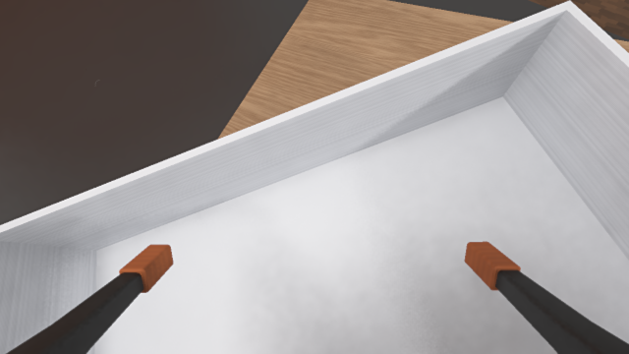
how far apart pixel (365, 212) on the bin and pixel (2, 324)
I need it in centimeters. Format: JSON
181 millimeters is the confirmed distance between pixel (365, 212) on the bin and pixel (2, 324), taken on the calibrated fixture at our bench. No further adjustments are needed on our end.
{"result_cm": 18.1}
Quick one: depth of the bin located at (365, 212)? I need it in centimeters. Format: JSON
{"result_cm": 15.3}
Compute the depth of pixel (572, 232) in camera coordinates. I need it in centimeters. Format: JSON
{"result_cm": 13}
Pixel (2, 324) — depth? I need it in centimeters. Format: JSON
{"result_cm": 12.2}
